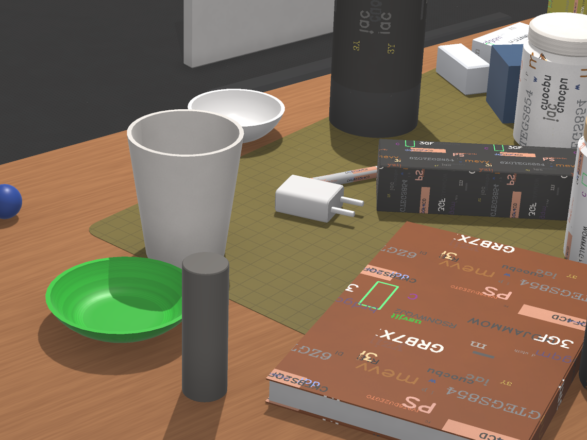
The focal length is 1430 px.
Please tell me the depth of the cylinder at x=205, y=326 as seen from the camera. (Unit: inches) 32.2 in
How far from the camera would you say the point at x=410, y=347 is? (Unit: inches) 34.4 in
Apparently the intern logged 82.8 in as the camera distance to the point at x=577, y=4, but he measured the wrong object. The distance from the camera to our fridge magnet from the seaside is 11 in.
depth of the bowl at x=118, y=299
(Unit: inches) 36.9 in
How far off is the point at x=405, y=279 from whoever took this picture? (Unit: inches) 37.3 in
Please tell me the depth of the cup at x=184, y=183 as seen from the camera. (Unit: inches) 37 in
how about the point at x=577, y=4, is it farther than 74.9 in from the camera nope
